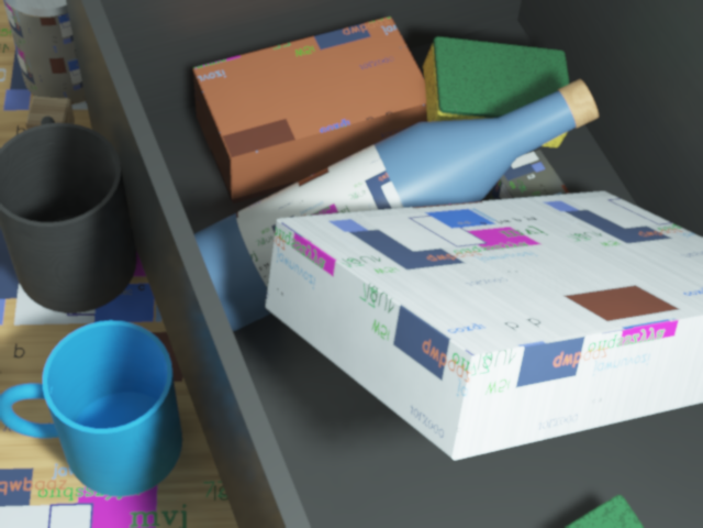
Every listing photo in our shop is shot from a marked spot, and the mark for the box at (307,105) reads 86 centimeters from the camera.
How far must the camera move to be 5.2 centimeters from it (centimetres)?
80.8
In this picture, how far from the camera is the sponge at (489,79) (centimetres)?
84.6
